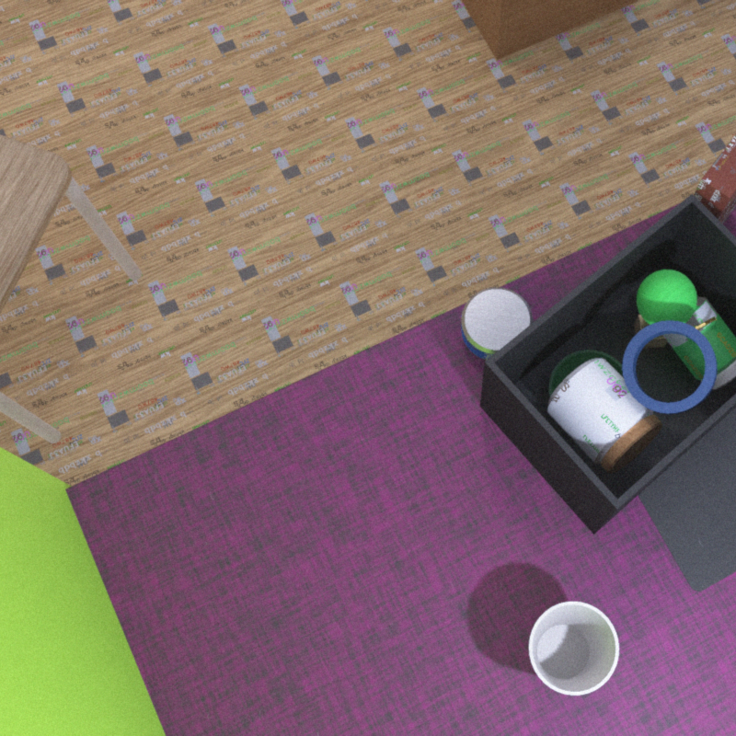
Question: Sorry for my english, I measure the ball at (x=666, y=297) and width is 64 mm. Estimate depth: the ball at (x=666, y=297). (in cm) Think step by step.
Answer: True size = 6.4 cm, as given
Endpoints: (636, 298), (695, 295)
Size in the image = sqrt((695 - 636)^2 + (298 - 295)^2) = 59 px
Focal length: about 1020 px
Distance = focal length * true size / size in the image = 1020 * 6.4 / 59 = 110.6 cm
